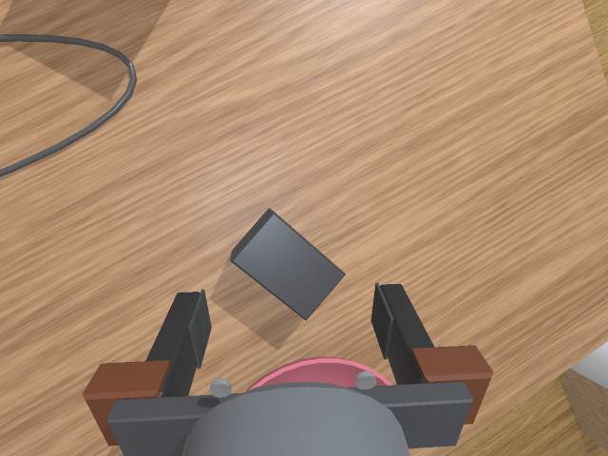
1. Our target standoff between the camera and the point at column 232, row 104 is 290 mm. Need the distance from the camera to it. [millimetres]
Roughly 226 mm
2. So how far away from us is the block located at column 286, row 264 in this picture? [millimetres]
Roughly 209 mm
